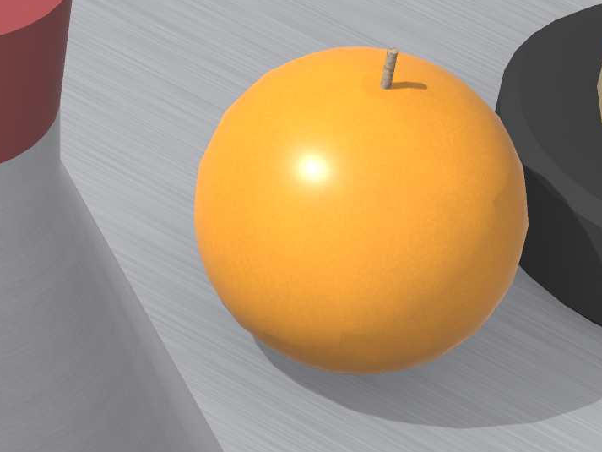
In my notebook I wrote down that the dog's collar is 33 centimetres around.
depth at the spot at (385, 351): 71 centimetres
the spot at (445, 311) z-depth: 70.7 centimetres
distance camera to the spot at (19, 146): 30.3 centimetres
